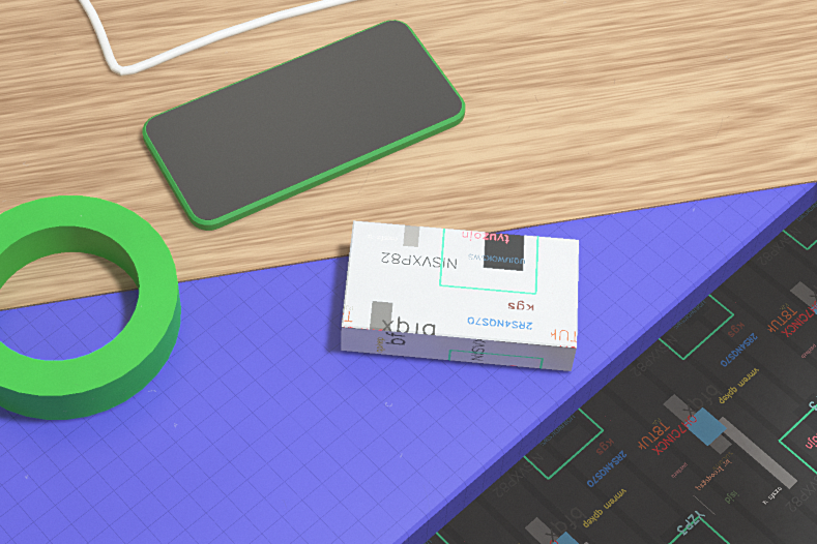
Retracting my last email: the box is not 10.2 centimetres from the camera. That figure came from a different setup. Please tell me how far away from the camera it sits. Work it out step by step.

Real size ≈ 11.0 cm
Edge pixels: (346, 284), (577, 305)
Size in the image = sqrt((577 - 346)^2 + (305 - 284)^2) = 232 px
Focal length ≈ 1750 px
Depth = focal length * real size / size in the image = 1750 * 11.0 / 232 = 83.0 cm
